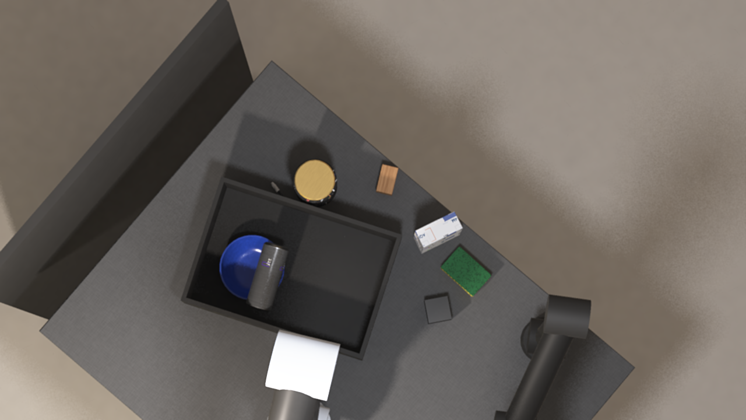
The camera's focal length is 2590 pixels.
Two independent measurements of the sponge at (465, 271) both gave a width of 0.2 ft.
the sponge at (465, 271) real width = 0.2 ft
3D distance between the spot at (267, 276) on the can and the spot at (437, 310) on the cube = 1.2 ft
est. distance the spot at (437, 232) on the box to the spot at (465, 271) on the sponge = 0.6 ft
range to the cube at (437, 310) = 18.1 ft
